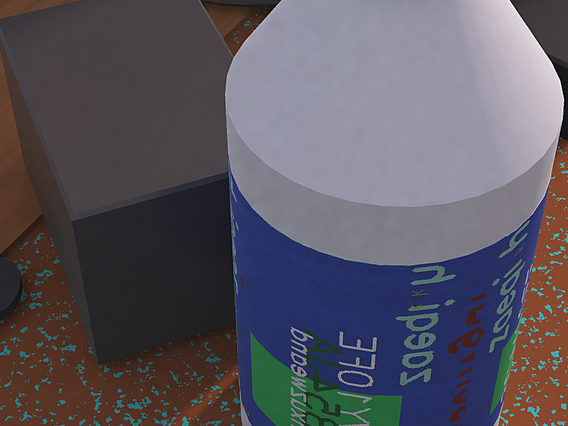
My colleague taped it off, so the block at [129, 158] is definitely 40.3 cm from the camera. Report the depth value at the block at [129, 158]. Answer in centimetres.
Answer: 40.3
